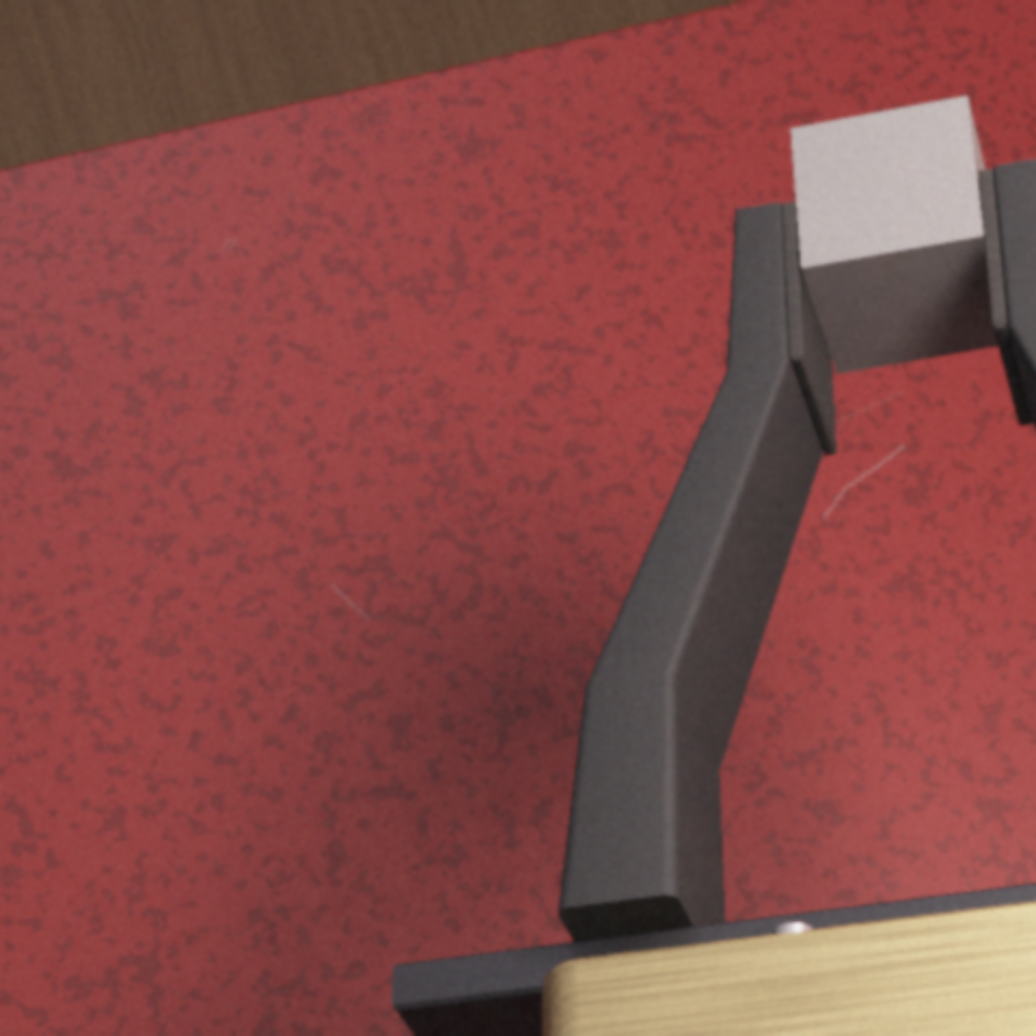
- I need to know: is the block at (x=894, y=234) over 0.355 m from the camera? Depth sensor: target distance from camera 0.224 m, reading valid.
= no
